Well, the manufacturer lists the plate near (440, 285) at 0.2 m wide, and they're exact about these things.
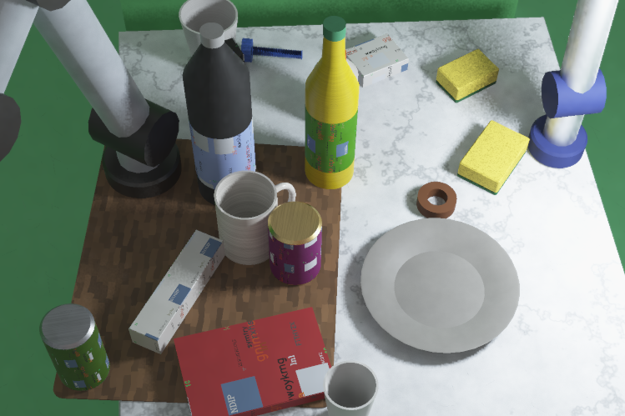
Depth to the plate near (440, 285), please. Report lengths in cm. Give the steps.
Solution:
Real size ≈ 20.0 cm, as given
Endpoints: (361, 269), (518, 301)
Size in pixels = √((518 - 361)² + (301 - 269)²) = 160 px
Focal length ≈ 980 px
Distance from the camera = focal length · real size / size in pixels = 980 · 20.0 / 160 = 122.5 cm
